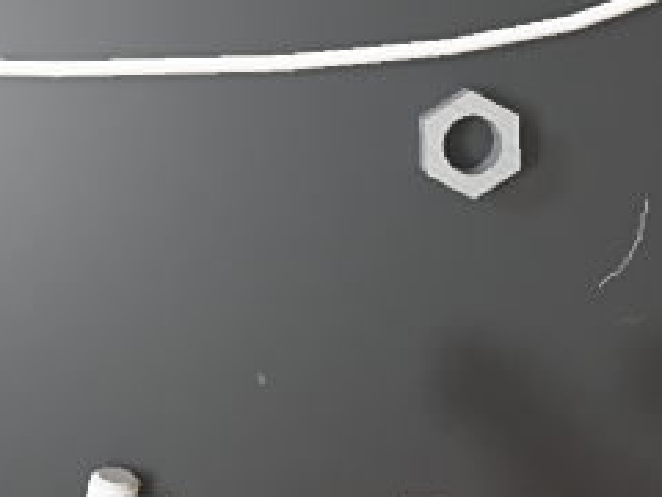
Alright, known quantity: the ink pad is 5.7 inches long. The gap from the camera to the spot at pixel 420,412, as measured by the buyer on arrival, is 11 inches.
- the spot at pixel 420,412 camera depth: 11 inches.
